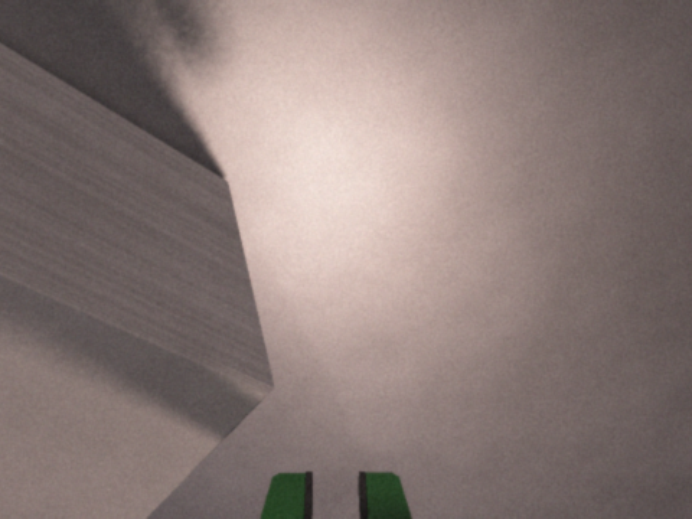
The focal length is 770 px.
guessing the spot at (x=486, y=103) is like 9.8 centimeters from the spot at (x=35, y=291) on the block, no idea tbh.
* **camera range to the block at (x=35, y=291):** 11.9 centimeters
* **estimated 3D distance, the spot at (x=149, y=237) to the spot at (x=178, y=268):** 0.9 centimeters
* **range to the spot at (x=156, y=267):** 14.7 centimeters
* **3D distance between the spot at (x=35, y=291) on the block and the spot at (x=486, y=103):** 13.6 centimeters
